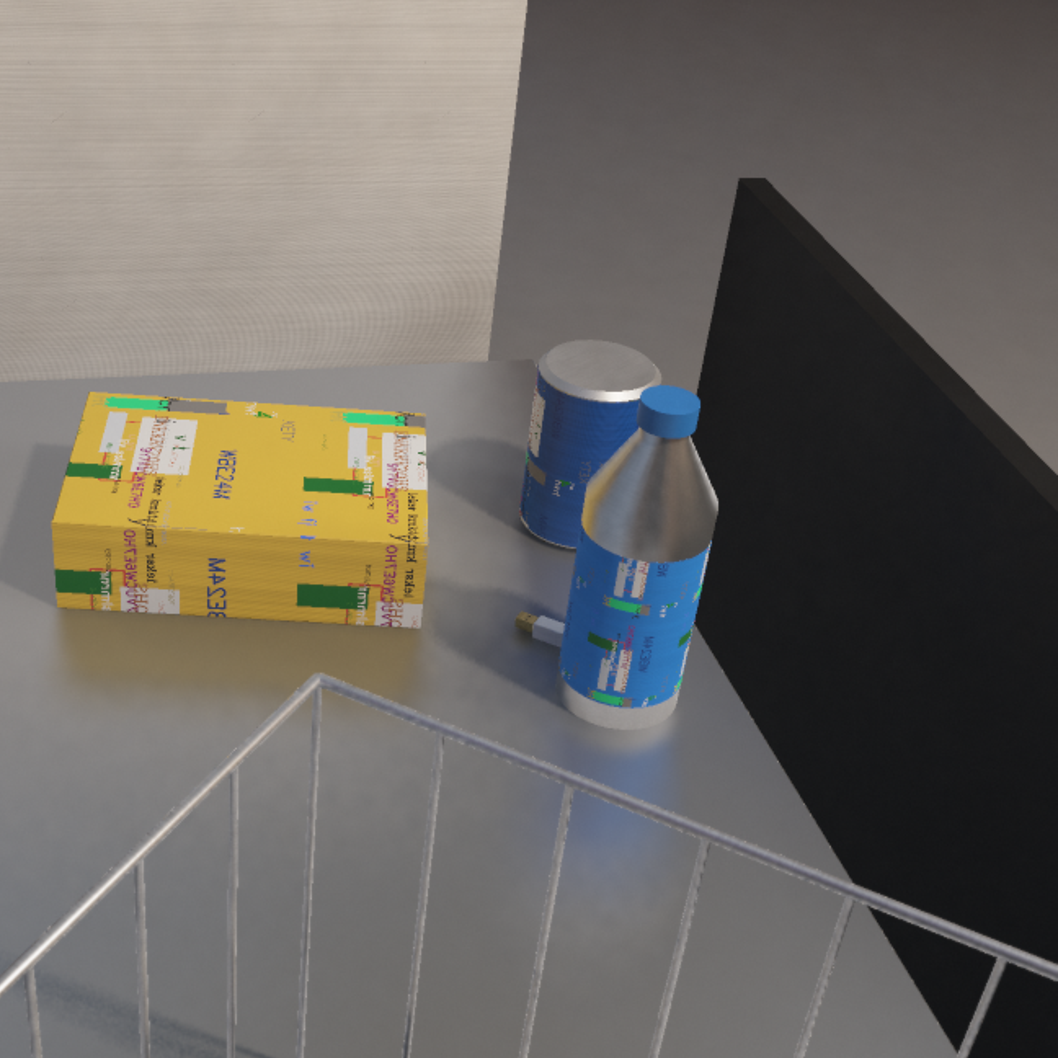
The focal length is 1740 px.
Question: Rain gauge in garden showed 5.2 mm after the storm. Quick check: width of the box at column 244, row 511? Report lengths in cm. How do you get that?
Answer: Distance from the camera ≈ 97.8 cm
Opposite edges: (58, 498), (427, 520)
Size in the image = √((427 - 58)² + (520 - 498)²) = 370 px
True size = distance from the camera · size in the image / focal length = 97.8 · 370 / 1740 = 20.8 cm
